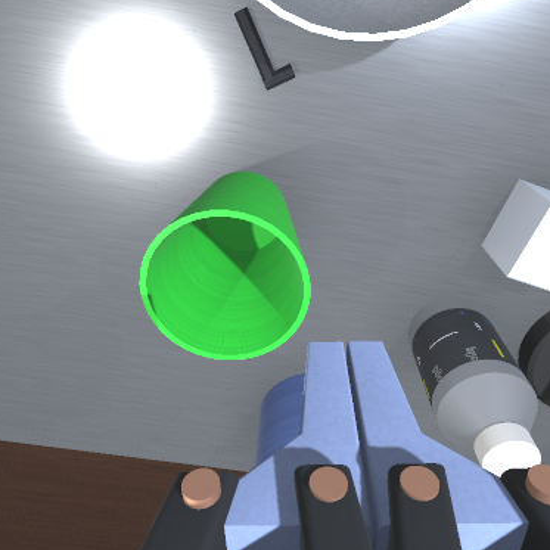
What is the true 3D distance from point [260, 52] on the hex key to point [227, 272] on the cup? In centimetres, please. approx. 12.9 centimeters
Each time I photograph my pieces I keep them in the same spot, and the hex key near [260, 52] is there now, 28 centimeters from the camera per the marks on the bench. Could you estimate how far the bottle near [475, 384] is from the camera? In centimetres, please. approx. 27.9 centimeters
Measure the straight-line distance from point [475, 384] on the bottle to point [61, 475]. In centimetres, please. approx. 154.5 centimeters
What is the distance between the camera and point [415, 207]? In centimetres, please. approx. 32.5 centimeters
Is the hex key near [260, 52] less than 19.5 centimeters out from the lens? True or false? false
